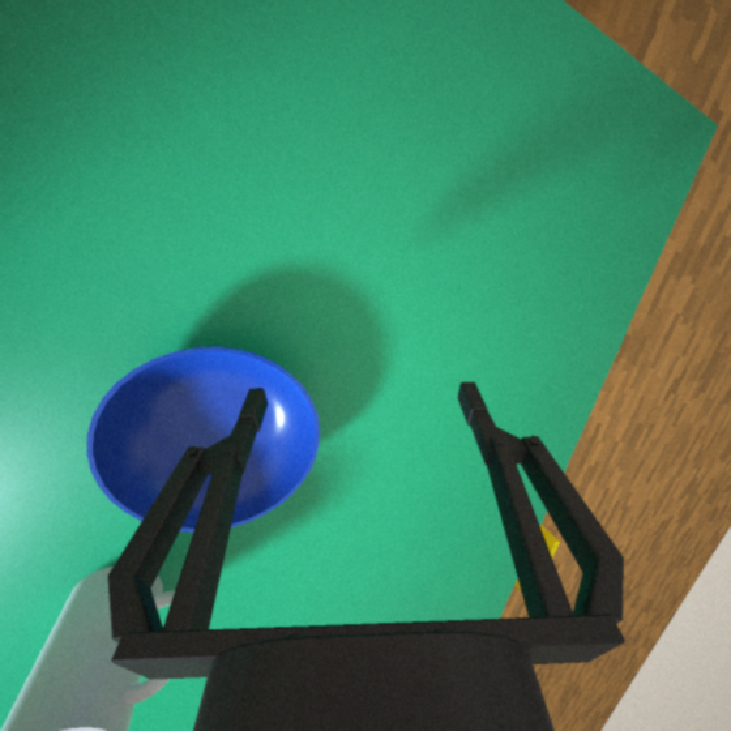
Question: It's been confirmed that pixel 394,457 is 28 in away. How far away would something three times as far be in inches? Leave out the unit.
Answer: 84

